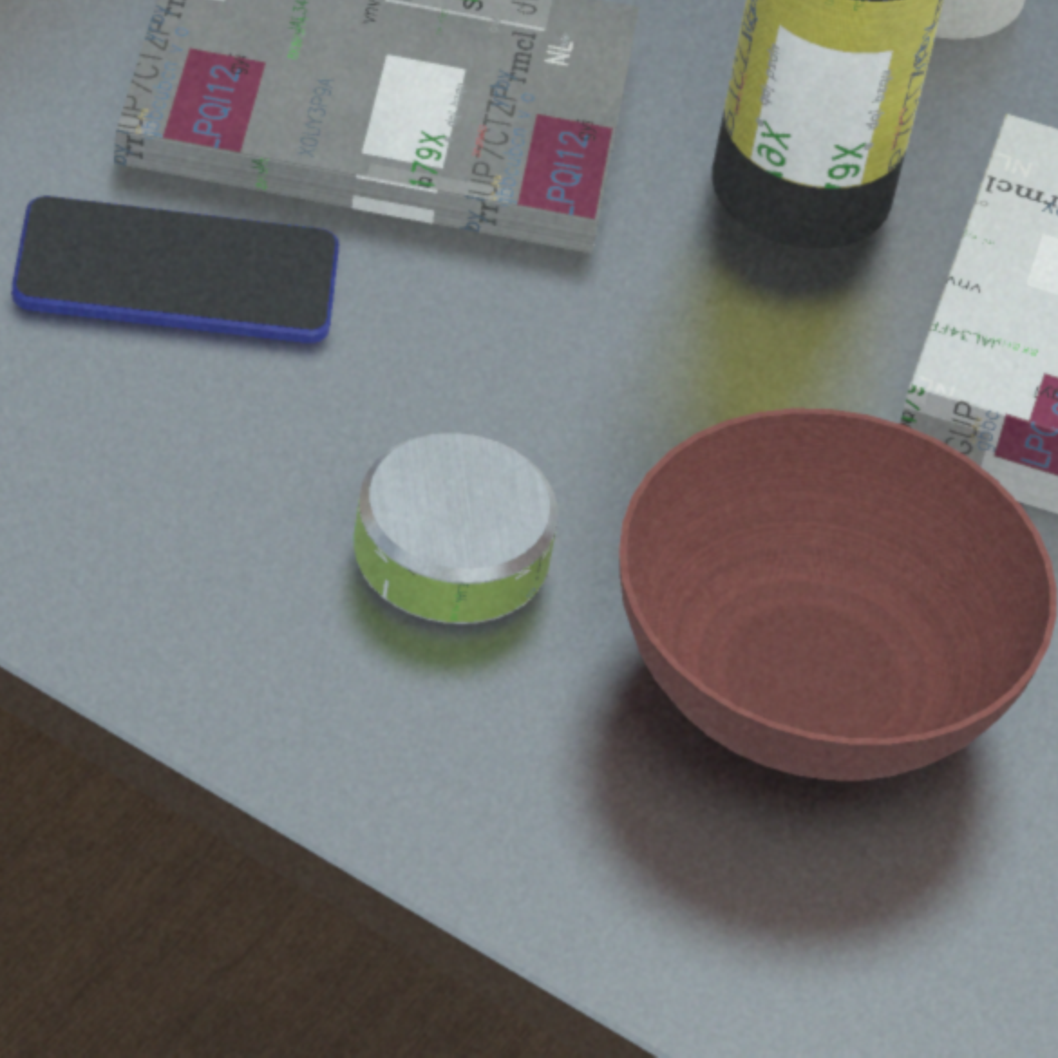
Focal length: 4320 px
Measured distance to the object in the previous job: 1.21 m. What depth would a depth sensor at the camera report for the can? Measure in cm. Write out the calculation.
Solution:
True size ≈ 8.3 cm
Edge pixels: (358, 510), (552, 546)
Size in pixels = √((552 - 358)² + (546 - 510)²) = 197 px
Distance = focal length × true size / size in pixels = 4320 × 8.3 / 197 = 182.0 cm
